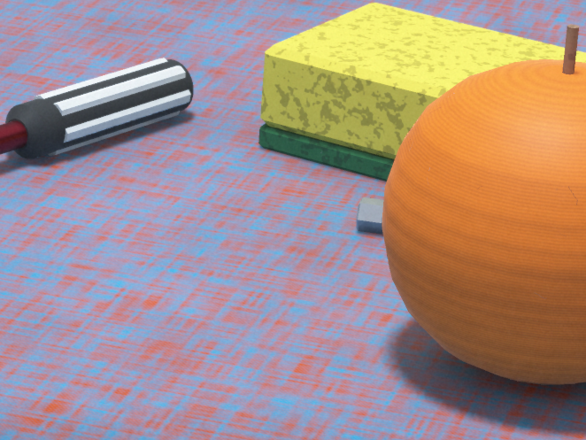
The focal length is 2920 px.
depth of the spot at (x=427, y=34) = 76.2cm
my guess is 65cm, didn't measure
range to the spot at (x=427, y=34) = 76.2cm
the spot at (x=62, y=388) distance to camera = 60.6cm
